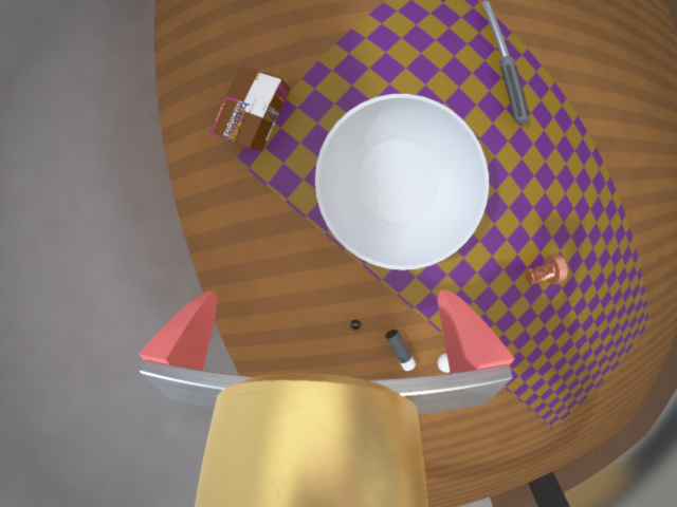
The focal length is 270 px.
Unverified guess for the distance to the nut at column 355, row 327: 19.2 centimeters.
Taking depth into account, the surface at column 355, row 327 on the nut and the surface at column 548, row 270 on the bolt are 20.7 centimeters apart.
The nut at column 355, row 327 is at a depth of 26.1 centimeters.
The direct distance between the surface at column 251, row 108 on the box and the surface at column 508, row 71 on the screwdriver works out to 22.3 centimeters.
